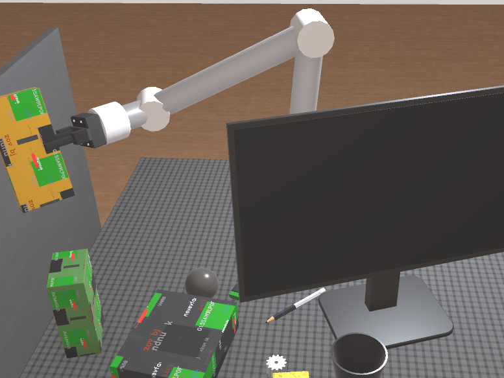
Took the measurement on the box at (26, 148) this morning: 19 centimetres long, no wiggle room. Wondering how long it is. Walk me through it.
Actual size = 19.0 cm (as stated)
No estimate is needed, so the answer is 19.0 cm.
